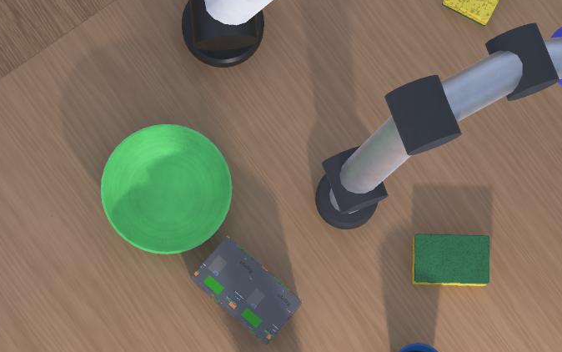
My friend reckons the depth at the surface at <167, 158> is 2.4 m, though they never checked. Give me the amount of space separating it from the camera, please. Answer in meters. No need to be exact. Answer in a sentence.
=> The z-distance from the camera to the surface at <167, 158> is 2.5 m.
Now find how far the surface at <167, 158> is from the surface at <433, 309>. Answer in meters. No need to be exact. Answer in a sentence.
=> From the surface at <433, 309> to the surface at <167, 158> it is 0.4 m.
